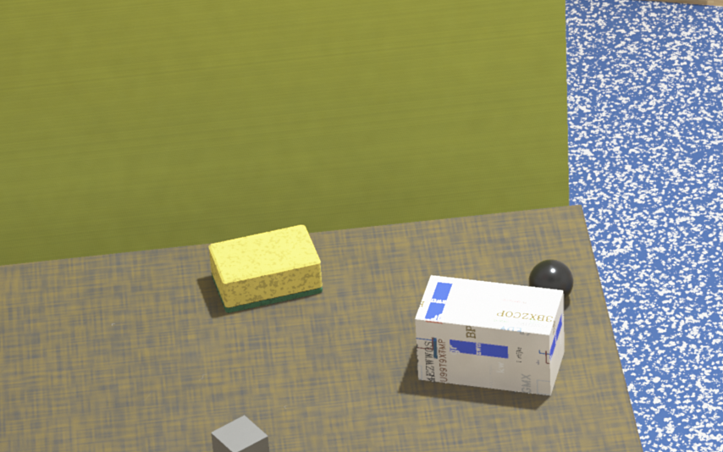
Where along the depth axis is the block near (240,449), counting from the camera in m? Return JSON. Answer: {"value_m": 3.13}
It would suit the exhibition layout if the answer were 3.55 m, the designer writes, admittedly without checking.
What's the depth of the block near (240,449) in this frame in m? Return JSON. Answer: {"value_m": 3.13}
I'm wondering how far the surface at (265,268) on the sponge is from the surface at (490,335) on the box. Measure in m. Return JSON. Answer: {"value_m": 0.26}
